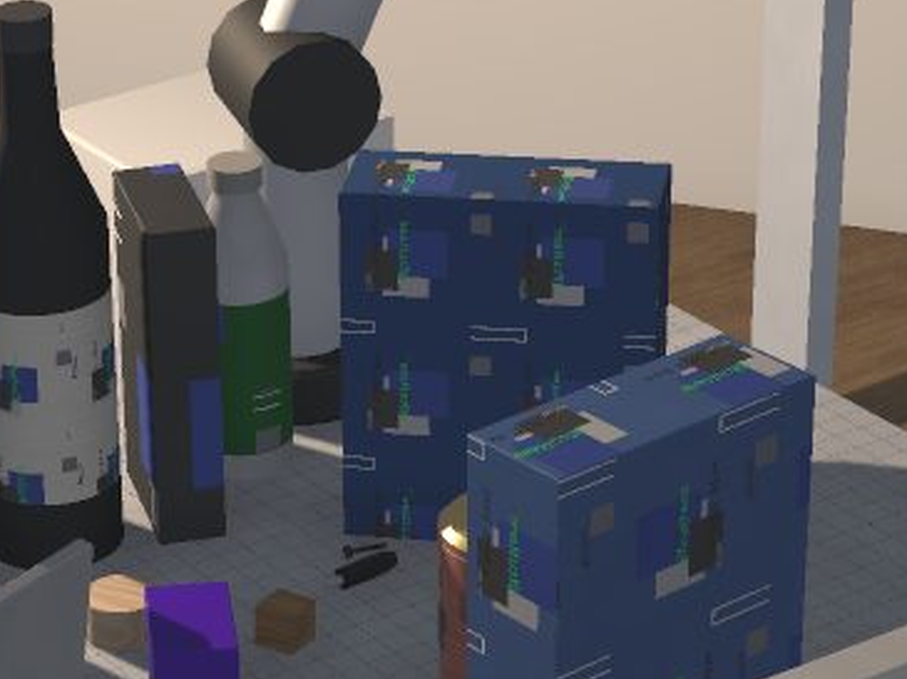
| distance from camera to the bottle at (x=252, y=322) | 6.9 feet |
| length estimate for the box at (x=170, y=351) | 0.7 feet |
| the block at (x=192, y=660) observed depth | 6.3 feet |
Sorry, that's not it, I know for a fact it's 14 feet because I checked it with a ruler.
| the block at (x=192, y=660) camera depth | 14 feet |
